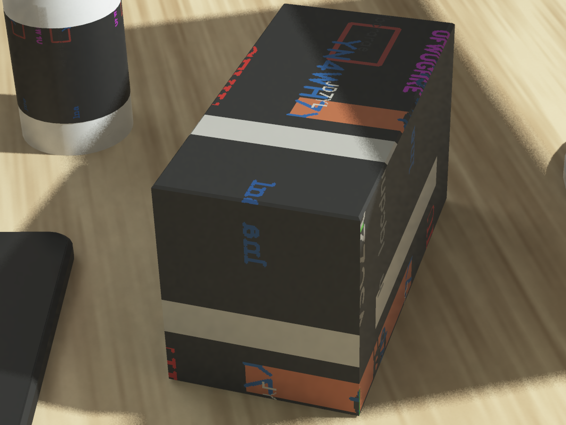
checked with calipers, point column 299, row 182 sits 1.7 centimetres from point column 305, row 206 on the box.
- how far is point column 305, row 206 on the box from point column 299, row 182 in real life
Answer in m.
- 0.017 metres.
